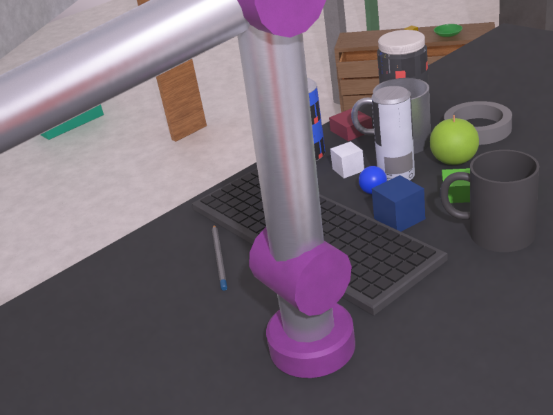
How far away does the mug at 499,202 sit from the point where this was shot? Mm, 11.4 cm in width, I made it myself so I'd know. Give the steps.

Physical size = 11.4 cm (your figure)
Edges: (440, 197), (536, 202)
Size in pixels = sqrt((536 - 440)^2 + (202 - 197)^2) = 96 px
Focal length: about 720 px
Depth = focal length * physical size / size in pixels = 720 * 11.4 / 96 = 85.5 cm
